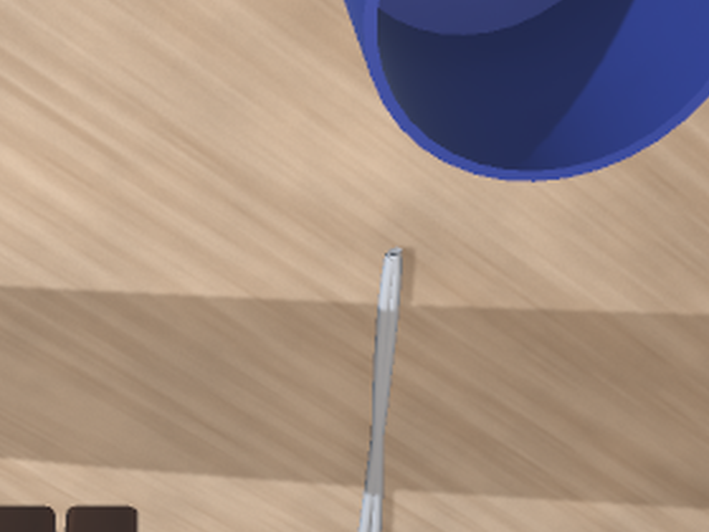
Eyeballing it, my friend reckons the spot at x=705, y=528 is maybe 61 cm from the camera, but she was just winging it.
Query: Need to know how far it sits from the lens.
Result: 53.4 cm
